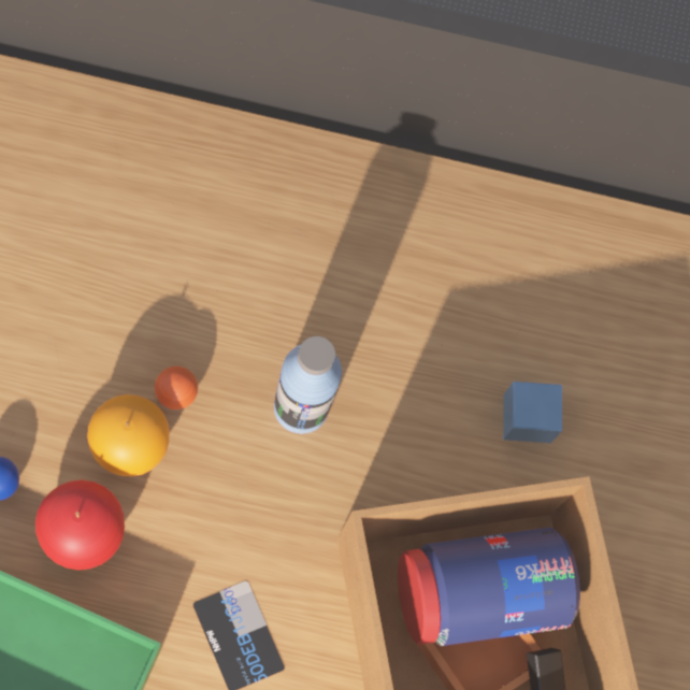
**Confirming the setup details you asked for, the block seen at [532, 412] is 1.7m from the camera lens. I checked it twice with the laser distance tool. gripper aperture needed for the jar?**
0.1m

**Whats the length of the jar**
0.18m

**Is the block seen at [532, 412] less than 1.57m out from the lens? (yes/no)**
no

